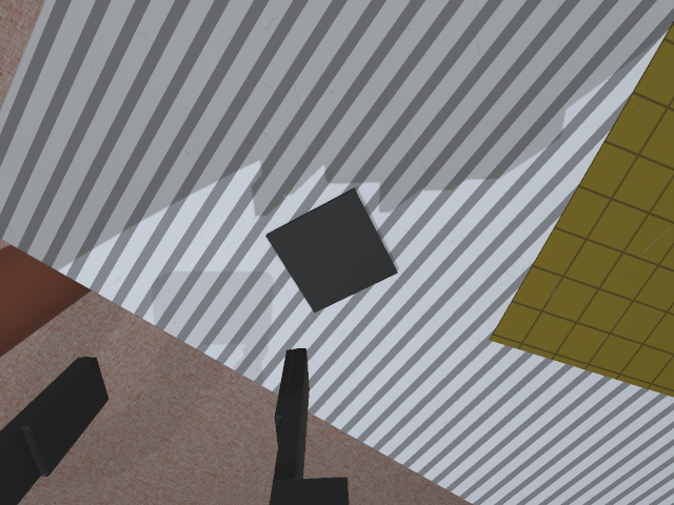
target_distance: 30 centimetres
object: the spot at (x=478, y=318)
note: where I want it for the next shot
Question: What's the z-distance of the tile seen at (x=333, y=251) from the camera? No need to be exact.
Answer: 23 centimetres

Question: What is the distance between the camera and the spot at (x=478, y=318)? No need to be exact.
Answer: 25 centimetres

